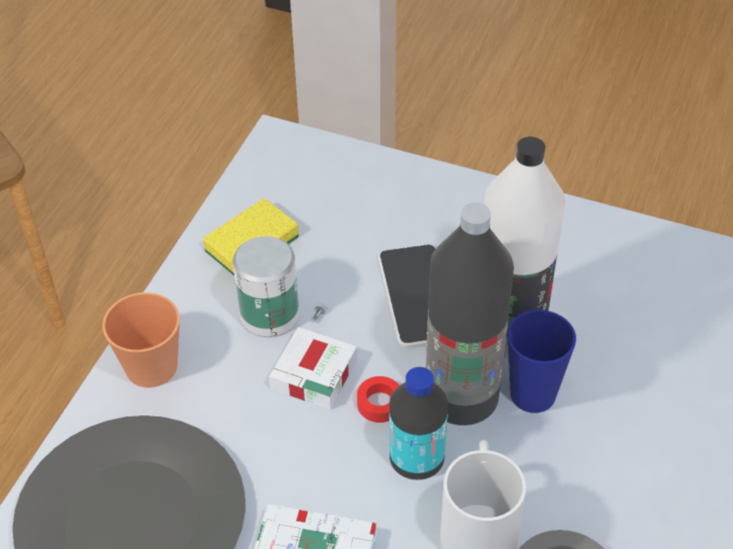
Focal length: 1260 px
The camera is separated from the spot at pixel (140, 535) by 1.38 meters.
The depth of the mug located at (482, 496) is 1.38 meters.
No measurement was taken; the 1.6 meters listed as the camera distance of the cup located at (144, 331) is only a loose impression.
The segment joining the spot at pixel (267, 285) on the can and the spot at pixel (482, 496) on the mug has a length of 0.35 meters.
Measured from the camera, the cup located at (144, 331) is 1.53 meters away.
